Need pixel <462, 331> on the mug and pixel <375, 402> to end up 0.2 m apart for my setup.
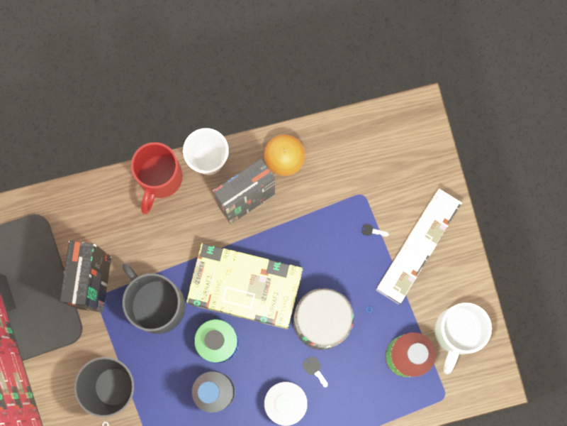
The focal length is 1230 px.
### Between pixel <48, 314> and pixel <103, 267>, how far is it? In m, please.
0.13 m.

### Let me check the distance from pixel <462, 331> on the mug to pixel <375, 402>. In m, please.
0.18 m.

